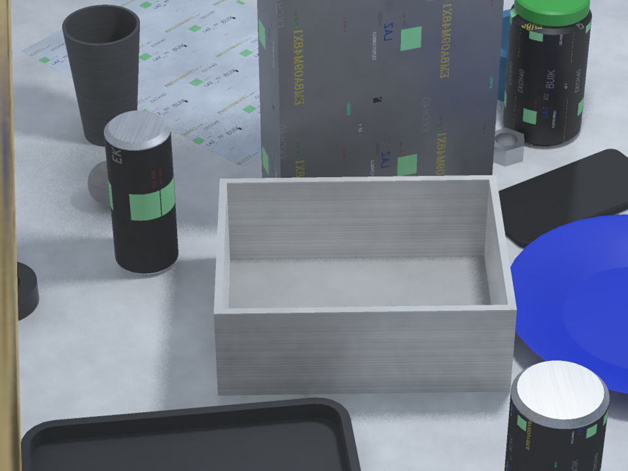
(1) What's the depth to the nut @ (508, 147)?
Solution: 5.4 ft
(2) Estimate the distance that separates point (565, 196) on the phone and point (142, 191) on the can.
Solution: 1.2 ft
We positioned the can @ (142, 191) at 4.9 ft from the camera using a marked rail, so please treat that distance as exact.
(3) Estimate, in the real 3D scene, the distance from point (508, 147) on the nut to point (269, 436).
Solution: 1.4 ft
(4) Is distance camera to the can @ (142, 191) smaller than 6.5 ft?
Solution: yes
